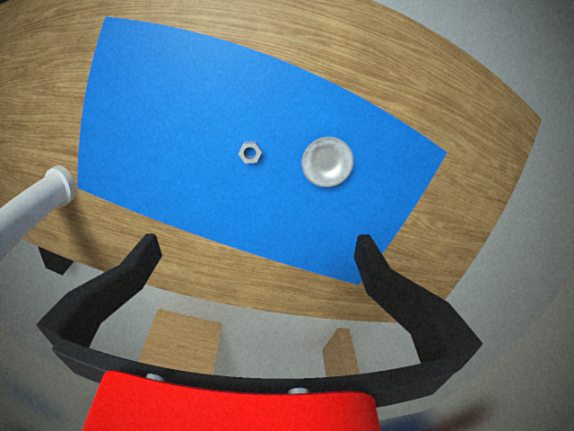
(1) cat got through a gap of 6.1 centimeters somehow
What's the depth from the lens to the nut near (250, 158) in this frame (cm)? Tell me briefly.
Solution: 39.3 centimeters from the camera.
